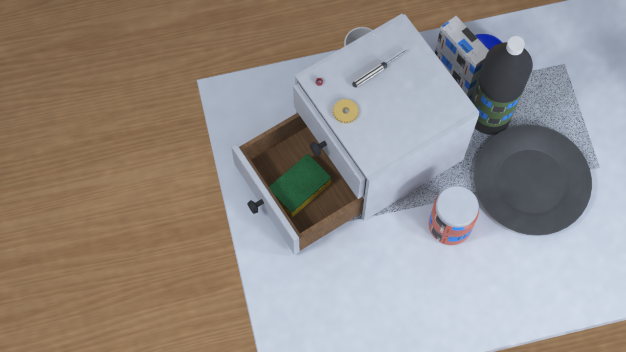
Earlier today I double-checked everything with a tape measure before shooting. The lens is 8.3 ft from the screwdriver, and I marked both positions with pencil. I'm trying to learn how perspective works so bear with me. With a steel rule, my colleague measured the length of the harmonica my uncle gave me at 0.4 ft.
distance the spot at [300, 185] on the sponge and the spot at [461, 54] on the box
1.7 ft
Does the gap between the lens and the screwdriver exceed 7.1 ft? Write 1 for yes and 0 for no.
1
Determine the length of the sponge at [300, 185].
0.5 ft
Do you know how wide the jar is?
0.3 ft
